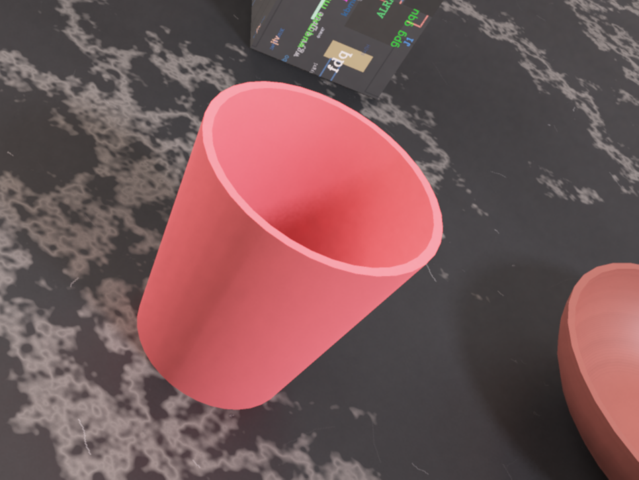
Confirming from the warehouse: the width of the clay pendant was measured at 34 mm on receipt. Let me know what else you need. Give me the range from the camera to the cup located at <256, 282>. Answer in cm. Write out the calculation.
Physical size ≈ 7.0 cm
Edges: (190, 156), (344, 334)
Size in the image = √((344 − 190)² + (334 − 156)²) = 235 px
Focal length ≈ 1060 px
Distance = focal length × physical size / size in the image = 1060 × 7.0 / 235 = 31.6 cm
